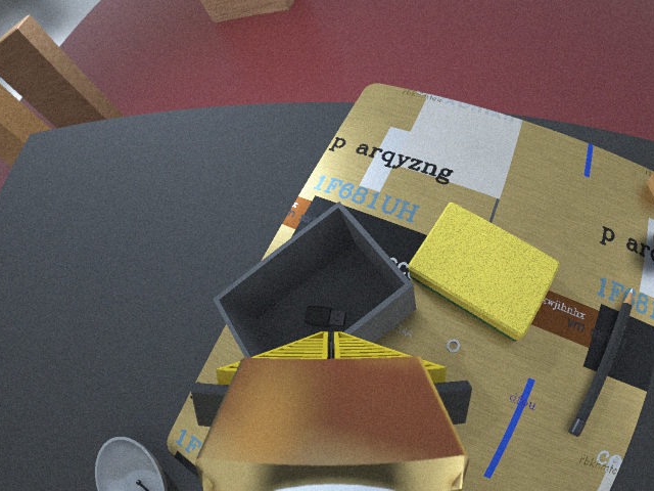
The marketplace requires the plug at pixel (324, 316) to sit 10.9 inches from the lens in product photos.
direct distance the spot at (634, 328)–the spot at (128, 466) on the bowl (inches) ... 19
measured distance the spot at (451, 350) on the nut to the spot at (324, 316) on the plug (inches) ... 4
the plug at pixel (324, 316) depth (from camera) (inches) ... 11.4
